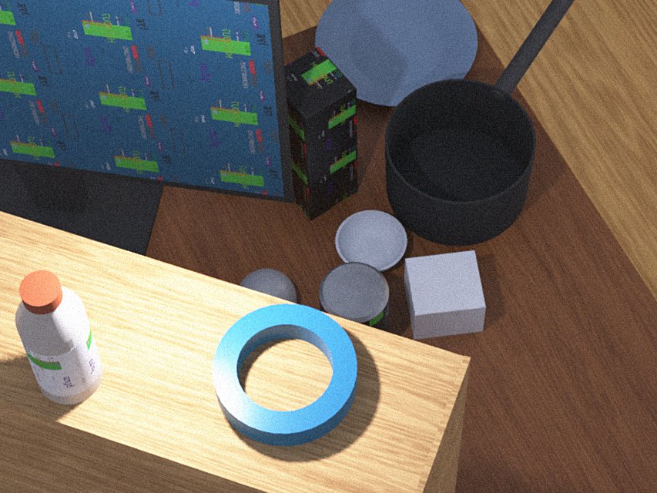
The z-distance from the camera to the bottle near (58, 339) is 122 cm.
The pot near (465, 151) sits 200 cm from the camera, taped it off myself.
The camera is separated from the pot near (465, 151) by 200 cm.
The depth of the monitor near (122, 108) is 173 cm.
